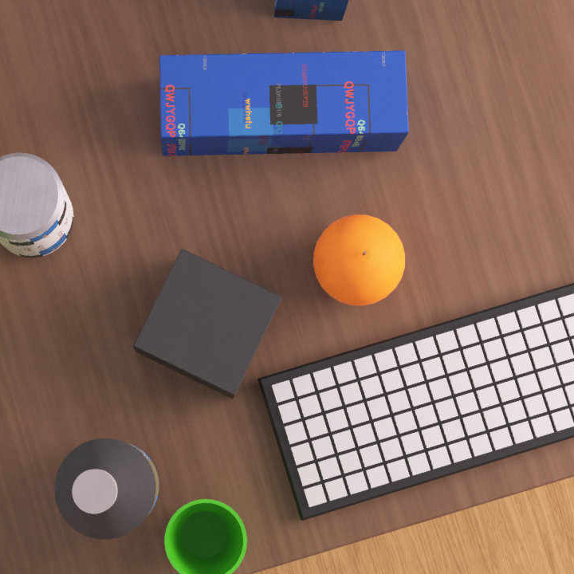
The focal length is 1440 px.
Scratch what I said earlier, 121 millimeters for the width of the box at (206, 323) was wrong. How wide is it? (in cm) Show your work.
Distance from the camera: about 122.7 cm
Endpoints: (156, 299), (257, 347)
Apparent size = sqrt((257 - 156)^2 + (347 - 299)^2) = 112 px
Actual size = distance from the camera * apparent size / focal length = 122.7 * 112 / 1440 = 9.5 cm
